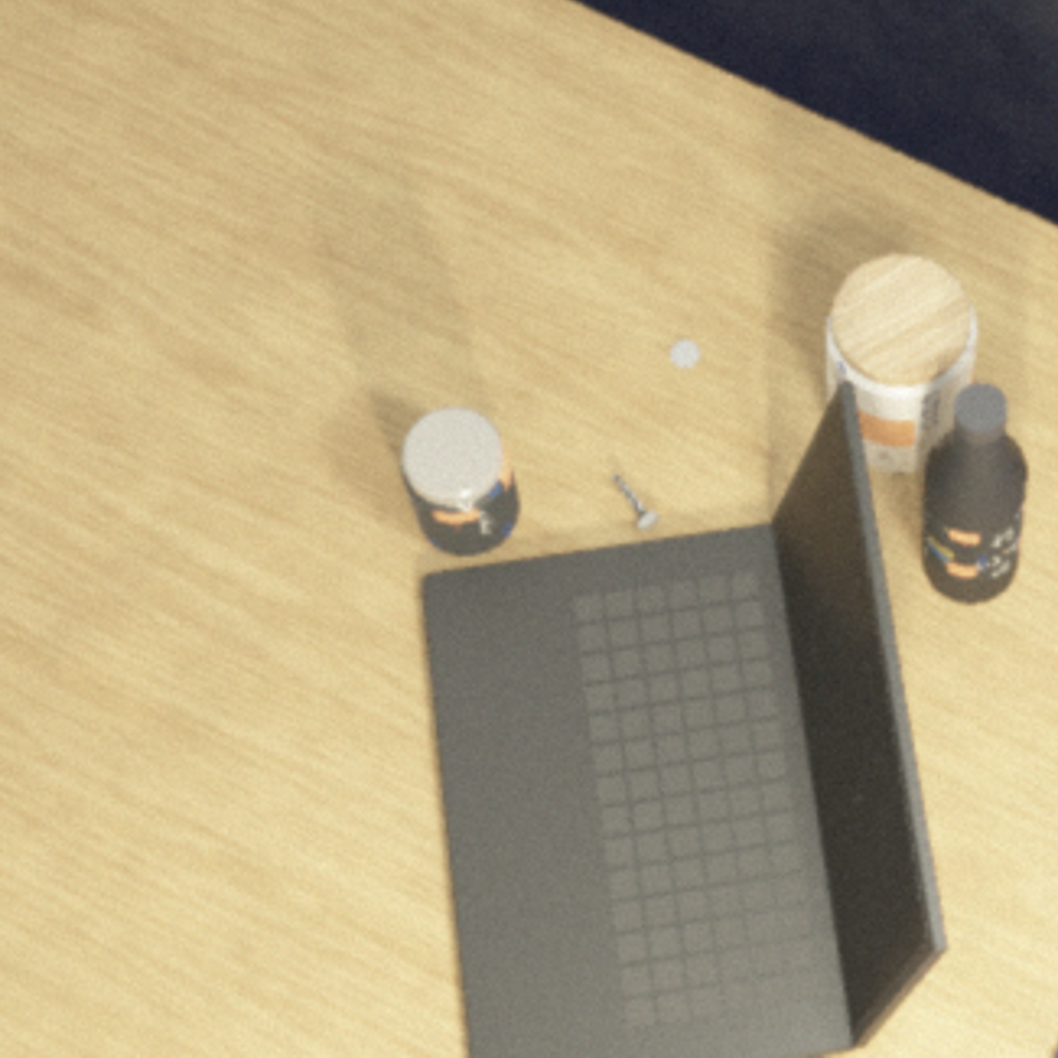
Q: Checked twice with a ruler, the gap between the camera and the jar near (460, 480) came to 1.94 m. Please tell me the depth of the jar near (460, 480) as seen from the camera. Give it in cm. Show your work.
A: Depth: about 194.0 cm (from the question)
Answer: 194.0 cm
